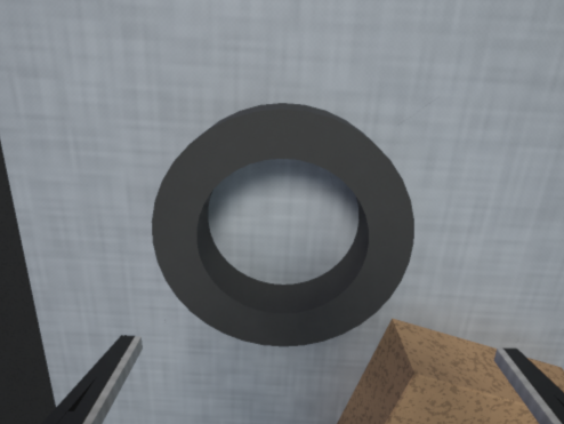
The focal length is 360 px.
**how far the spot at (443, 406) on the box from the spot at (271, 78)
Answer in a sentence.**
The 3D distance between the spot at (443, 406) on the box and the spot at (271, 78) comes to 6.8 inches.

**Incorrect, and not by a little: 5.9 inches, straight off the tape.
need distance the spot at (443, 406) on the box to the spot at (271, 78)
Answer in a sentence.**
The distance from the spot at (443, 406) on the box to the spot at (271, 78) is 5.9 inches.

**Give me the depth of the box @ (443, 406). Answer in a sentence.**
The depth at the box @ (443, 406) is 6 inches.

